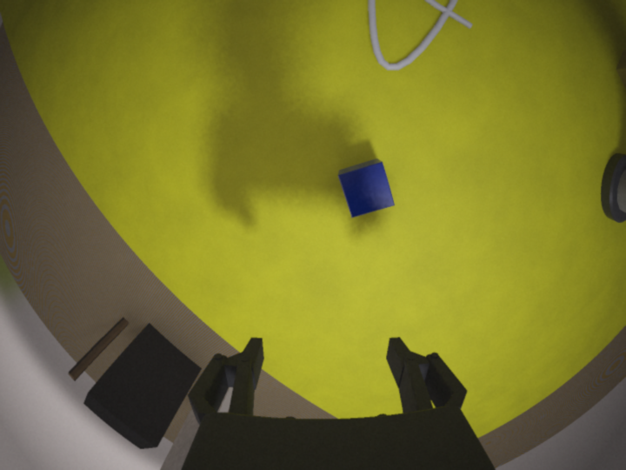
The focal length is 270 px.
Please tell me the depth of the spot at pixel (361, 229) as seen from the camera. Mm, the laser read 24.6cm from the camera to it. 24.6cm
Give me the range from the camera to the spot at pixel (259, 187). Around 24.4cm
